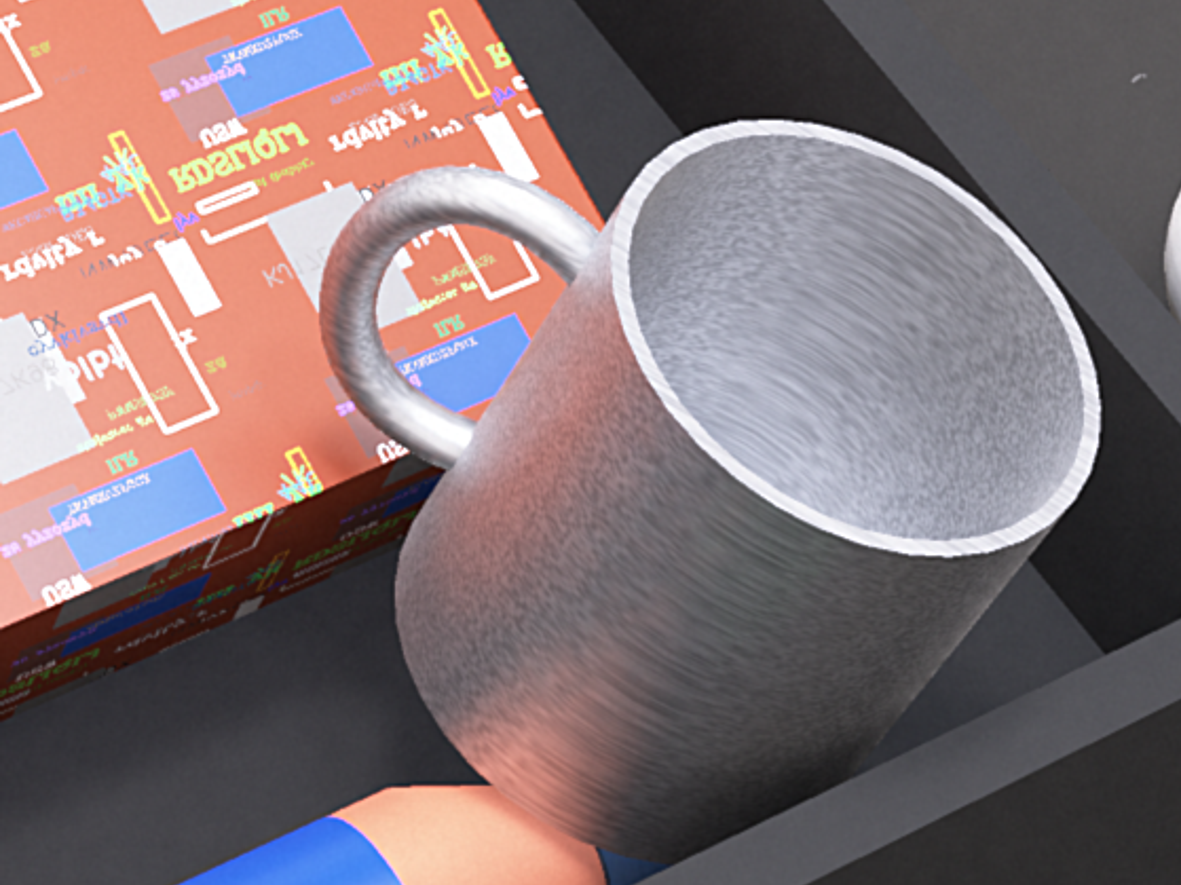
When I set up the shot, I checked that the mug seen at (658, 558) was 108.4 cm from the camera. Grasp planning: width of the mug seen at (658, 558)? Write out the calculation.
Distance from the camera ≈ 108.4 cm (your figure)
Opposite edges: (400, 556), (1095, 373)
Apparent span = √((1095 - 400)² + (556 - 373)²) = 719 px
Focal length ≈ 4990 px
Real span = distance from the camera × apparent span / focal length = 108.4 × 719 / 4990 = 15.6 cm
